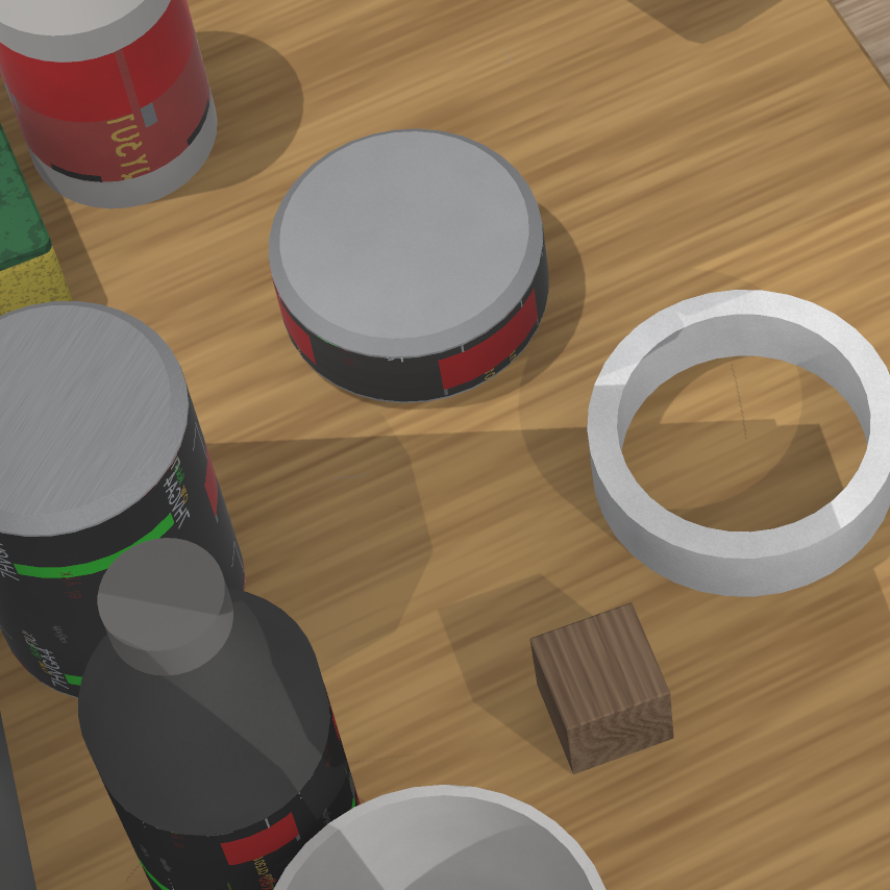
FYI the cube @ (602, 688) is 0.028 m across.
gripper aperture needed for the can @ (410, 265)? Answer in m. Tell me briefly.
0.069 m

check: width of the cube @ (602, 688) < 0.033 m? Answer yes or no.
Yes

